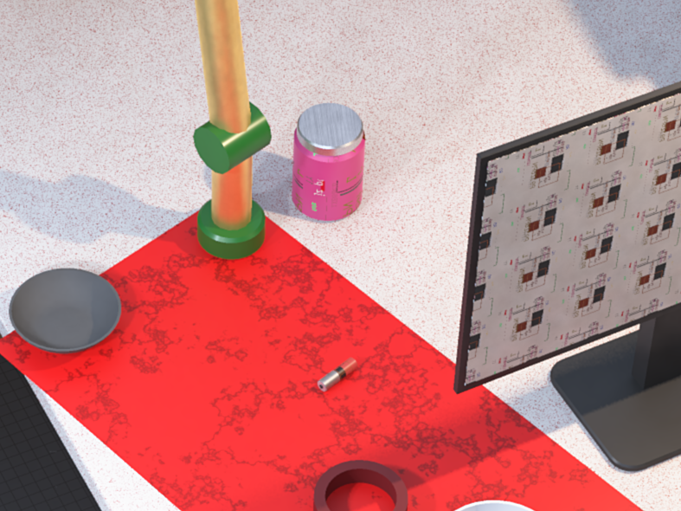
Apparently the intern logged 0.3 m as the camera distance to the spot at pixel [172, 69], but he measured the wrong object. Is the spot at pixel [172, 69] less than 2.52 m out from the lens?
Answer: no
